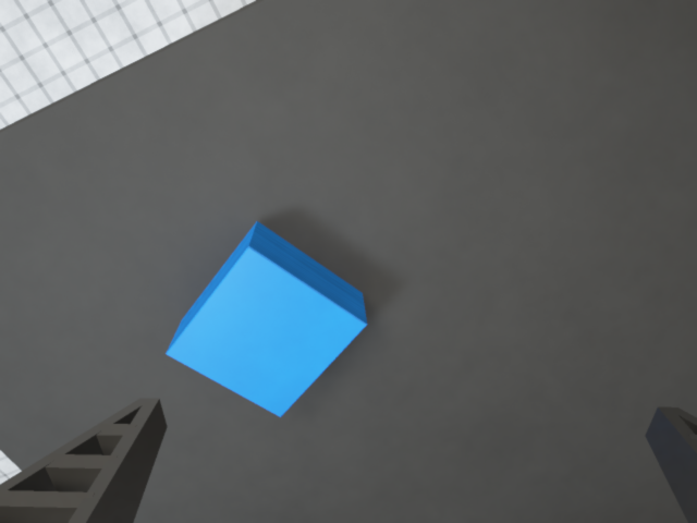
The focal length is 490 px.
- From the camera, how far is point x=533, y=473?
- 46.8 cm
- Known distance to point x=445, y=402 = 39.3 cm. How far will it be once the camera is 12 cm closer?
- 27.3 cm
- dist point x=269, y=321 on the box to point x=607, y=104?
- 24.5 cm
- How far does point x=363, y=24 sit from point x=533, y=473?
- 38.7 cm
